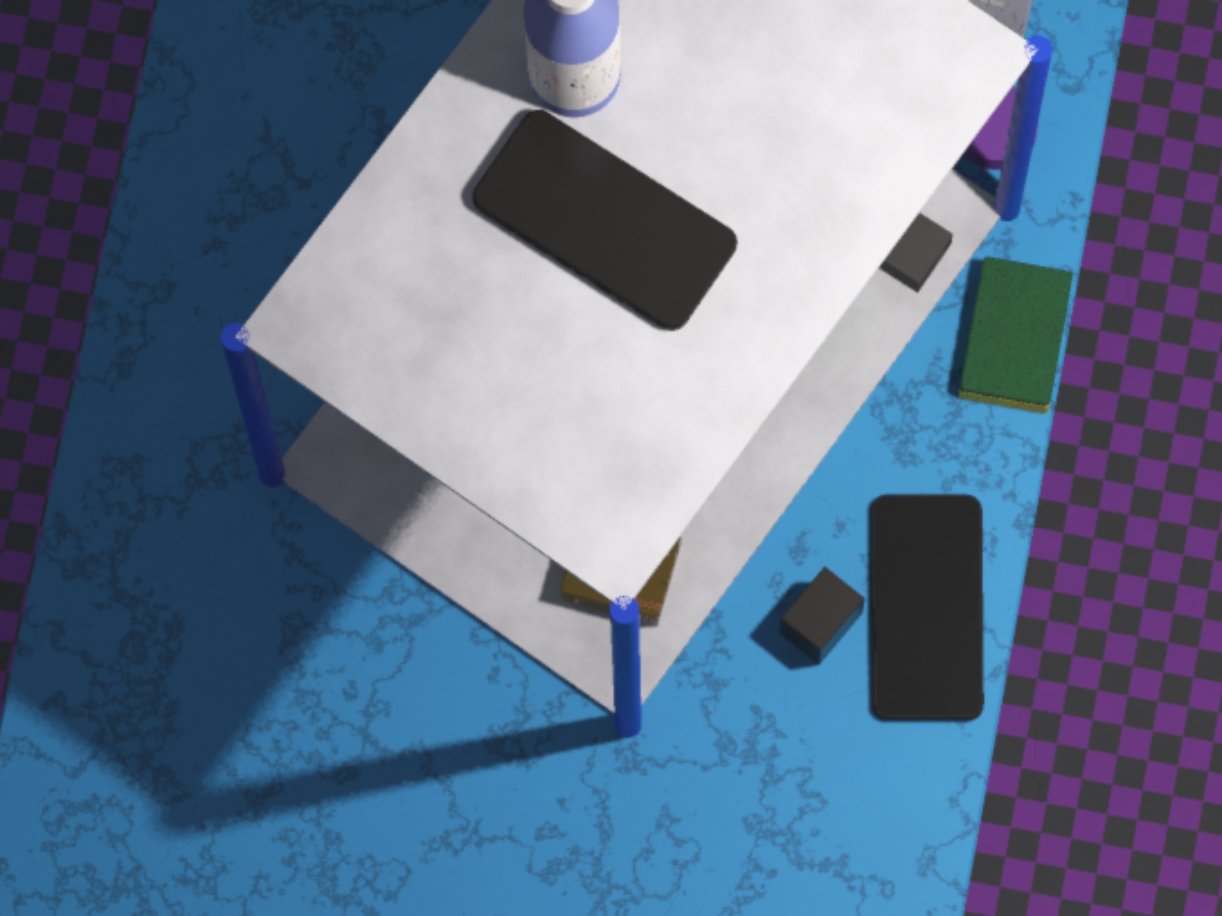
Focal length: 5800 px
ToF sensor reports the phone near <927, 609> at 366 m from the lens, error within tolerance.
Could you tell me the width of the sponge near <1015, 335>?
approx. 6 cm

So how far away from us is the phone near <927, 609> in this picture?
That 366 m doesn't fit this picture. I'd estimate 366 cm.

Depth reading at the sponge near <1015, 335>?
approx. 368 cm

